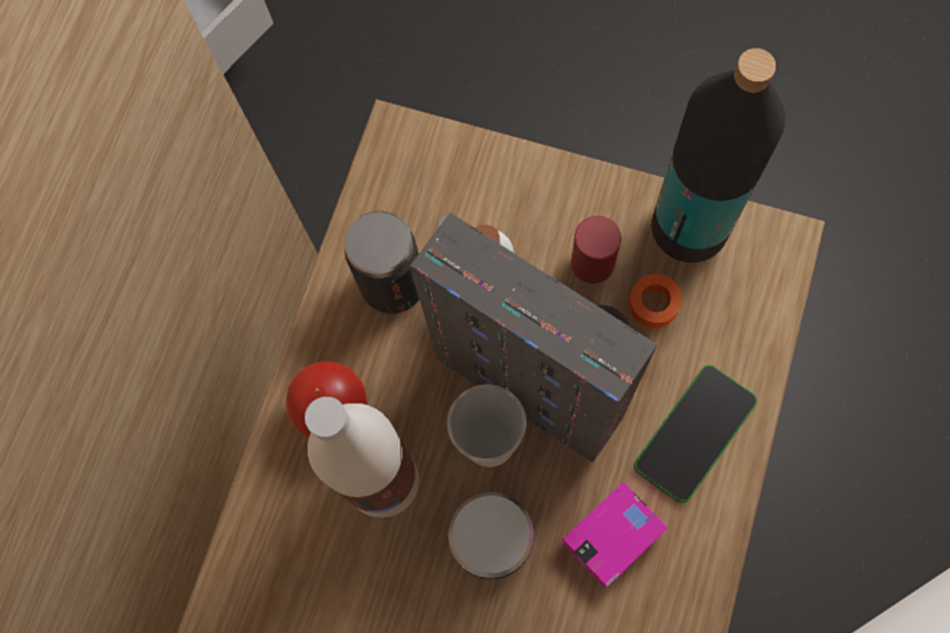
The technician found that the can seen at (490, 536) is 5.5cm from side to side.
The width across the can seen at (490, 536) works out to 5.5cm.
